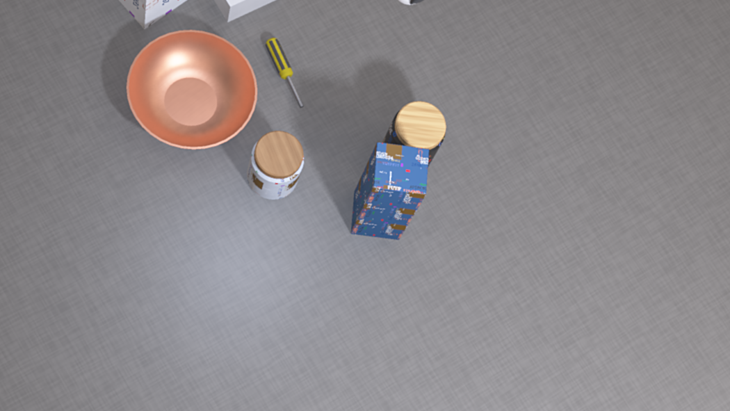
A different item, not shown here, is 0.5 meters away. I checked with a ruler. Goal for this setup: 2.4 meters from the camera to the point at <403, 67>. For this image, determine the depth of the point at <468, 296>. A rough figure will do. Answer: 2.1 meters
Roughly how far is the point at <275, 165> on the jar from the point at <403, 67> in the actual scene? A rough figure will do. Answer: 0.3 meters
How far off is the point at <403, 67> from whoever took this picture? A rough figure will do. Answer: 2.3 meters
